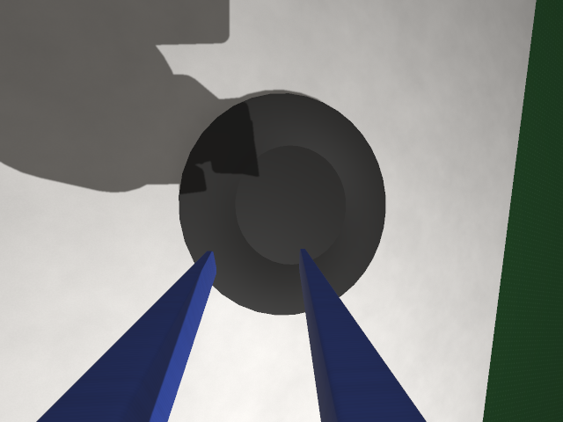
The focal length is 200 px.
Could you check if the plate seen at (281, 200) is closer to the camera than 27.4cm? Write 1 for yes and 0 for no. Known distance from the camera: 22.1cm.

1

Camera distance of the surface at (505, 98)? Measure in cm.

The camera is separated from the surface at (505, 98) by 35.8cm.

